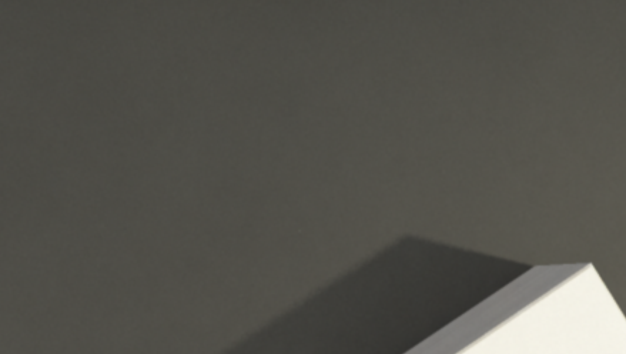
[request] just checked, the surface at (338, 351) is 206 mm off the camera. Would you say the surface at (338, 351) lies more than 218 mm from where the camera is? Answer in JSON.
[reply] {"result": false}
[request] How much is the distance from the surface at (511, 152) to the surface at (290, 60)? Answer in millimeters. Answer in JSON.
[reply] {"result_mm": 61}
